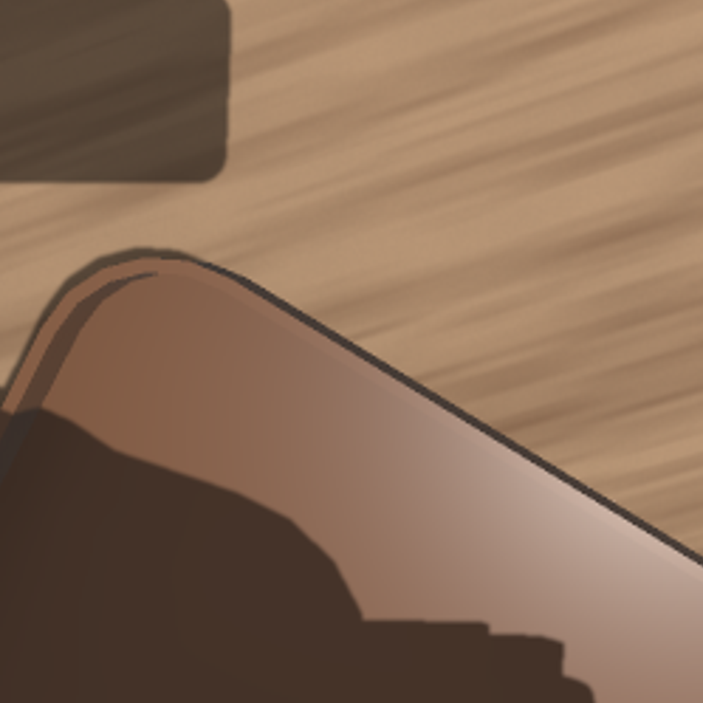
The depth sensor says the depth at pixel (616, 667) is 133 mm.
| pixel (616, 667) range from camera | 133 mm |
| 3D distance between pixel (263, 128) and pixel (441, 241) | 26 mm |
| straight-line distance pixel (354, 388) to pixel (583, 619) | 44 mm |
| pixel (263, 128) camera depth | 134 mm |
